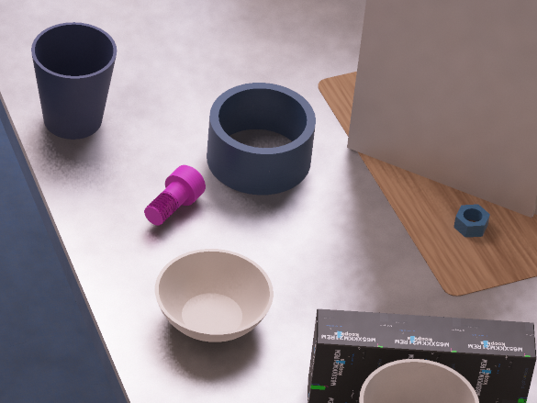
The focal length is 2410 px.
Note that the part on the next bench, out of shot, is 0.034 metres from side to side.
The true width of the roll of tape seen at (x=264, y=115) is 0.09 metres.
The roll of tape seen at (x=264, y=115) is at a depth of 2.12 metres.
